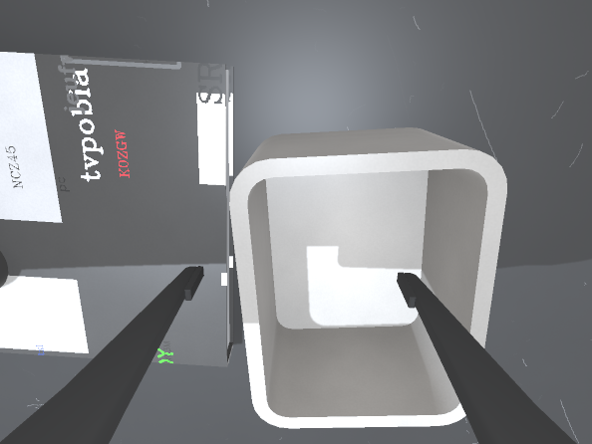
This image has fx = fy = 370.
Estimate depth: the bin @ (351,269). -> Its depth is about 18.6 cm.
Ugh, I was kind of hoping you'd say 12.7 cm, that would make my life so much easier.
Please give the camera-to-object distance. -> It's about 18.6 cm away.
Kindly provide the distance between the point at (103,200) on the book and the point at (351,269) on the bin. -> Roughly 11.8 cm in a straight line.
